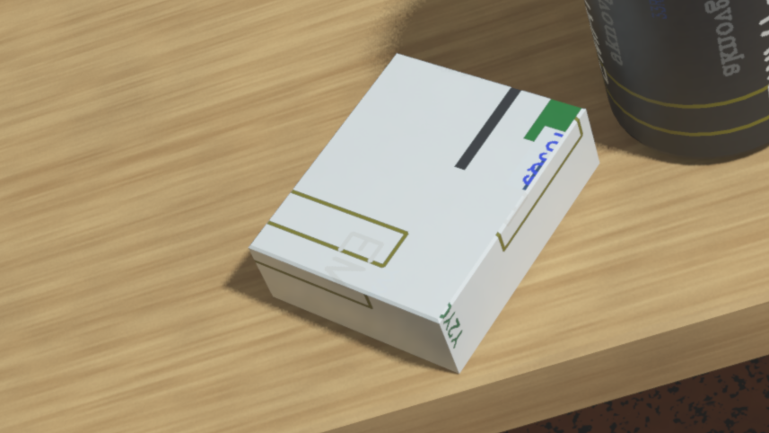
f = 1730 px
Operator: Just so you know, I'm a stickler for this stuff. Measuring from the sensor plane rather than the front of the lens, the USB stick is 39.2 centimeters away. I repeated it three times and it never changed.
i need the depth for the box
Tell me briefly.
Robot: 51.1 centimeters, roughly.
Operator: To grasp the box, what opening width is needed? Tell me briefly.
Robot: Somewhere near 7.4 centimeters.
